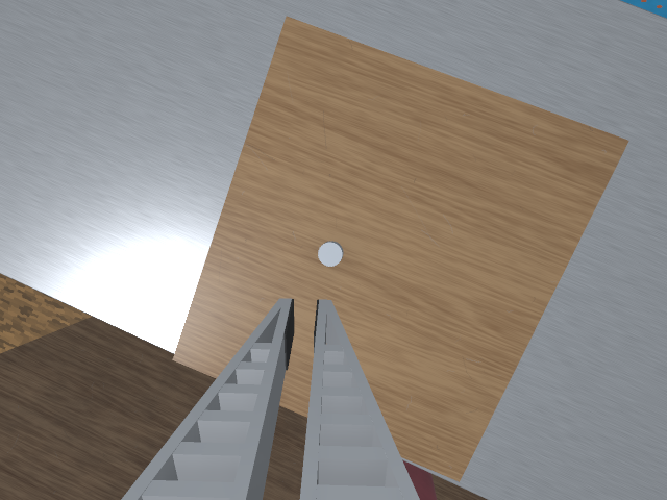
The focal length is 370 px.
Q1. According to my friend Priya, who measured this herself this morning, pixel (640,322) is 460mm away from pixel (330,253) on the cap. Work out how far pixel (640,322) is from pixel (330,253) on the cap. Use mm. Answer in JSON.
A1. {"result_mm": 460}

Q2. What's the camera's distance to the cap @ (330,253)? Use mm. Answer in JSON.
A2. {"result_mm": 559}

